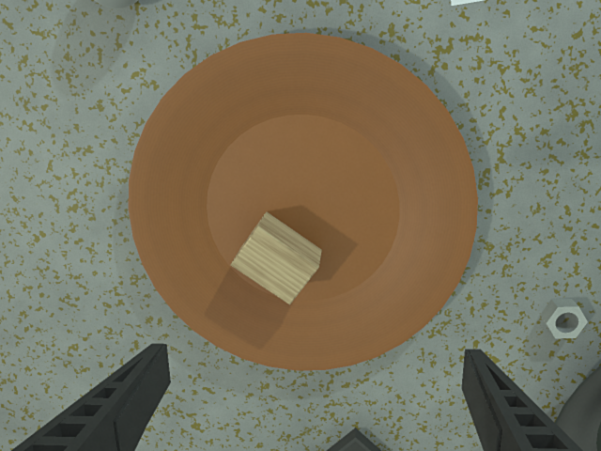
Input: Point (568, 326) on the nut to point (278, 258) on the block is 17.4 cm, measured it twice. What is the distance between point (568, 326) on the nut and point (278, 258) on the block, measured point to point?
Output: 17.4 cm
